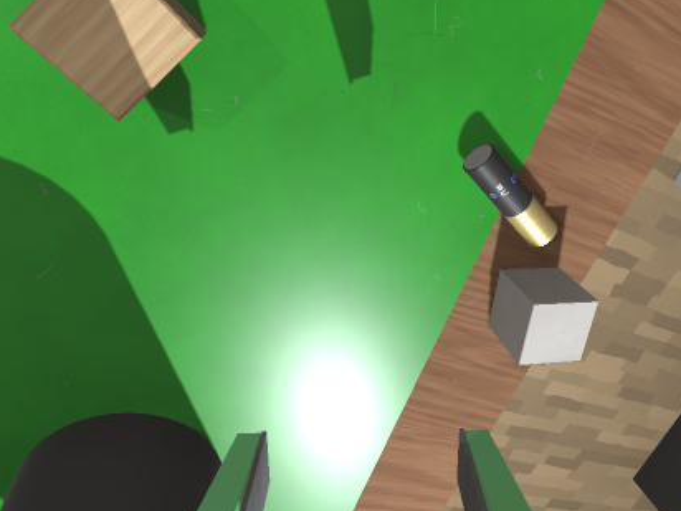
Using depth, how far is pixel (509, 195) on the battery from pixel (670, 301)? 1592 mm.
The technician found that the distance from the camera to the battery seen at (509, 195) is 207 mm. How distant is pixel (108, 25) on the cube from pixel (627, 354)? 1805 mm.
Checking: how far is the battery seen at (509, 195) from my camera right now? 207 mm.
